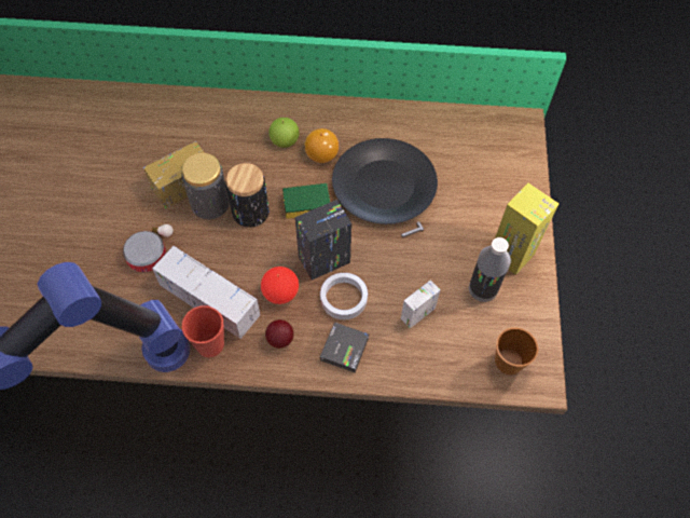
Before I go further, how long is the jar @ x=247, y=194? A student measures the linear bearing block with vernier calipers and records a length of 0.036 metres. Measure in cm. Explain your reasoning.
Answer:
Distance from the camera ≈ 154.2 cm
Opposite edges: (241, 164), (254, 226)
Apparent span = √((254 − 241)² + (226 − 164)²) = 63 px
Focal length ≈ 730 px
Real span = distance from the camera × apparent span ÷ focal length = 154.2 × 63 ÷ 730 = 13.3 cm
